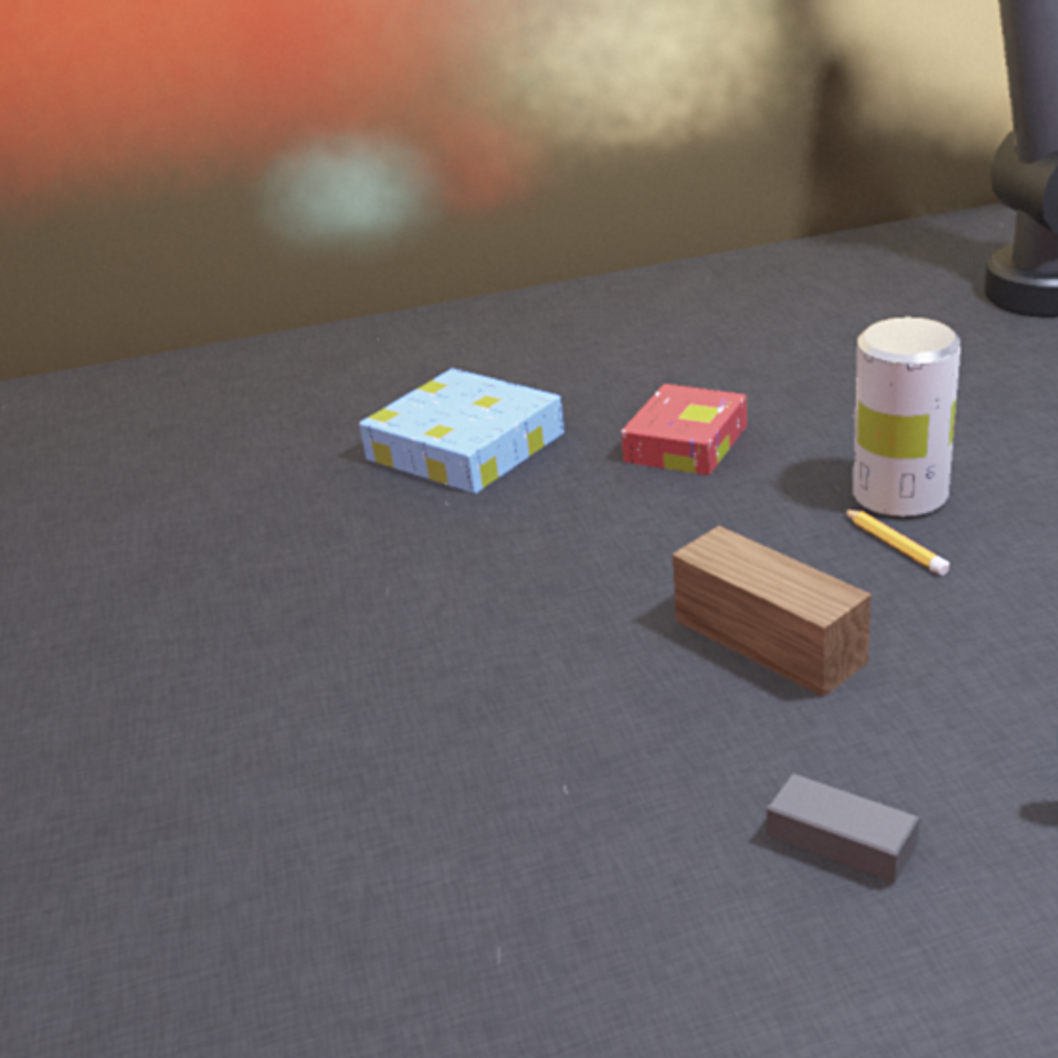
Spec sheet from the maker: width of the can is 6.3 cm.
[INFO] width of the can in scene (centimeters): 6.3
